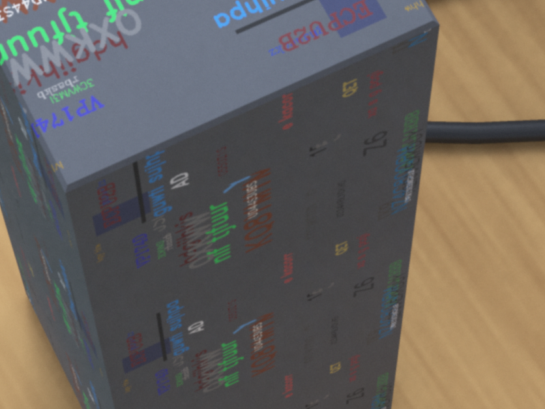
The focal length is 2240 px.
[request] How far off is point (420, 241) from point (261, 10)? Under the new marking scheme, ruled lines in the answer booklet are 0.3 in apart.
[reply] Around 8.1 in, point to point.
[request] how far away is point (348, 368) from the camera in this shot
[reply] 19.4 in from the camera.
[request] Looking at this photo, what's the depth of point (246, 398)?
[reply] Maybe 18.8 in.
